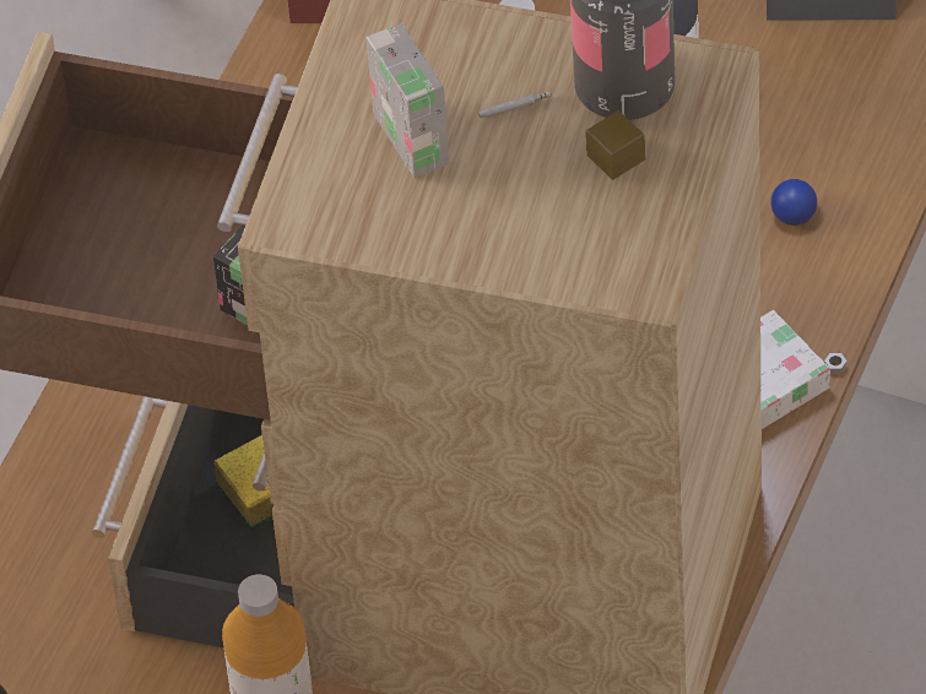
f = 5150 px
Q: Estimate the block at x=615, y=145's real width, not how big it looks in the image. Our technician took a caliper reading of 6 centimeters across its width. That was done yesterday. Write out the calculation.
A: True span ≈ 6.0 cm (given)
No estimate is needed, so the answer is 6.0 cm.
